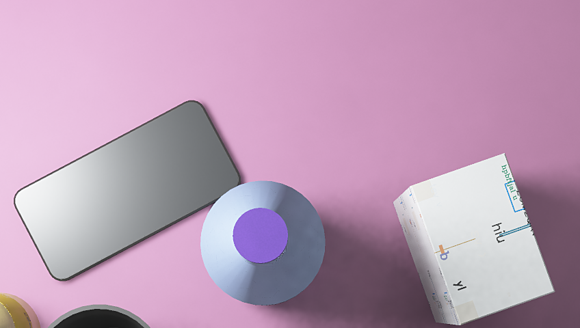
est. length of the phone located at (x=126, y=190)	152 millimeters
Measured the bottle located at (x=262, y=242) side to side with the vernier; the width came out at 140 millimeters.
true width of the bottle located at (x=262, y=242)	140 millimeters
